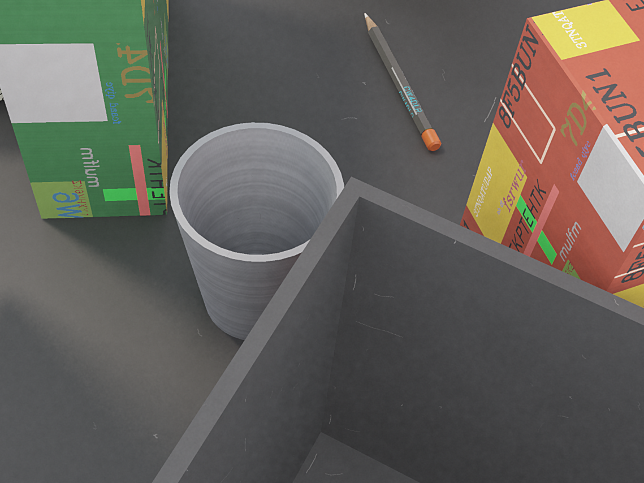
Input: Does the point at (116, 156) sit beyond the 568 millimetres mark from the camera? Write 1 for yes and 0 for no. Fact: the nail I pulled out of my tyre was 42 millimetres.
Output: 0
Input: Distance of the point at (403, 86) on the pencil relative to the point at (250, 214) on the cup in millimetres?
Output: 134
